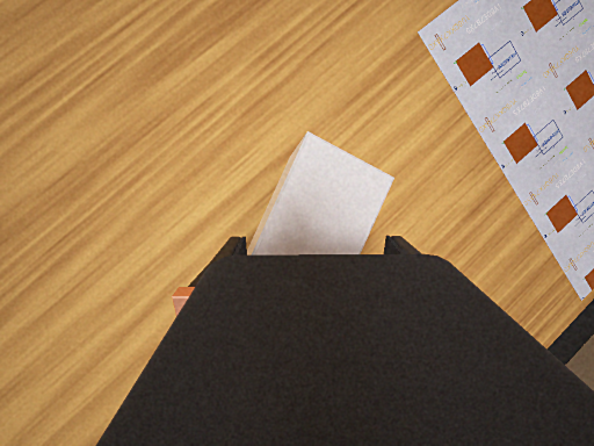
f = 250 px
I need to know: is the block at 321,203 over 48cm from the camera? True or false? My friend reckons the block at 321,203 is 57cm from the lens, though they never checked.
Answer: false
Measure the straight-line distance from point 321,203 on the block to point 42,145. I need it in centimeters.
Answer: approx. 18.7cm
